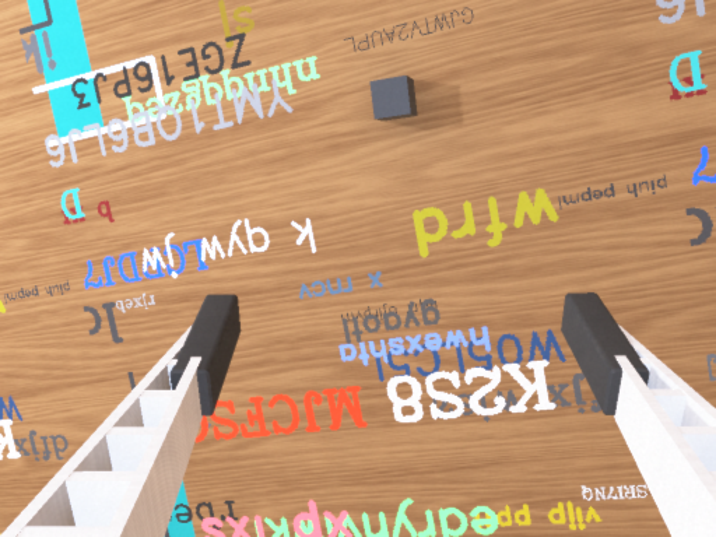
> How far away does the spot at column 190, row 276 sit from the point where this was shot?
46 centimetres
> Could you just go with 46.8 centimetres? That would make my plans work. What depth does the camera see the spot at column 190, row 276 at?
46 centimetres
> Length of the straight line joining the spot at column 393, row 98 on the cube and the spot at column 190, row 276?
18 centimetres
